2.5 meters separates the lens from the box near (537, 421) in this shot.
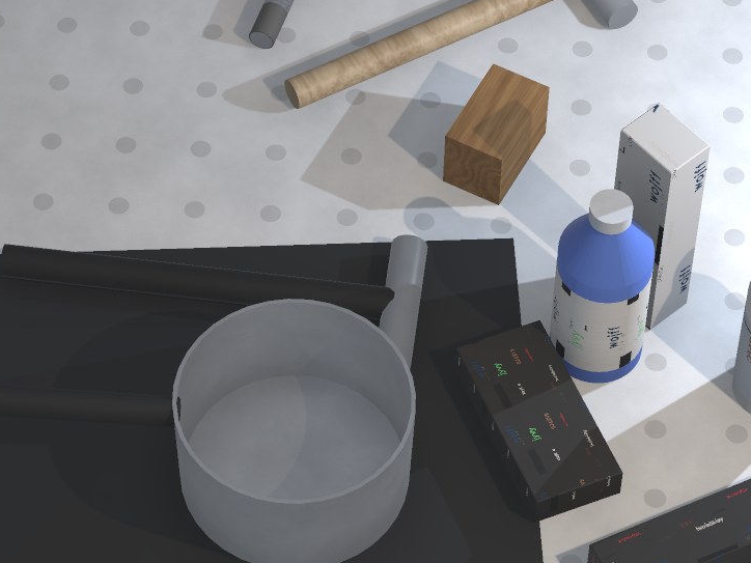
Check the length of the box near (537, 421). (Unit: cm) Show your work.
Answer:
Depth = 250.0 cm (as stated)
Edge pixels: (494, 334), (582, 505)
Span in the image = √((582 − 494)² + (505 − 334)²) = 192 px
Focal length ≈ 3490 px
Physical span = depth × span in the image / focal length = 250.0 × 192 / 3490 = 13.8 cm
